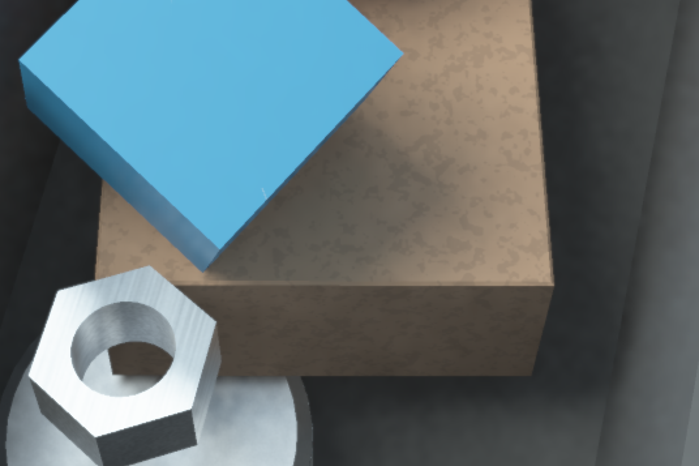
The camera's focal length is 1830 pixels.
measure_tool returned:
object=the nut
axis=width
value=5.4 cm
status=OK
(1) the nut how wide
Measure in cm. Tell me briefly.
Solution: 5.4 cm, going by the figure you gave.
